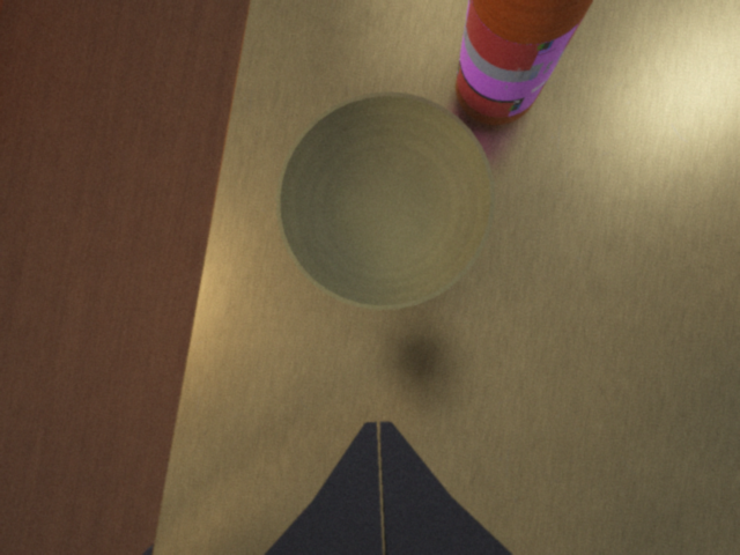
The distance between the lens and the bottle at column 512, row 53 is 24.1 cm.
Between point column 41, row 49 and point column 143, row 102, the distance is 35.3 cm.
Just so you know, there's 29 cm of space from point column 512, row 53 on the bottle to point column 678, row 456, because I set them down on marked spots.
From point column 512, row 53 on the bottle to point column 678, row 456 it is 29 cm.
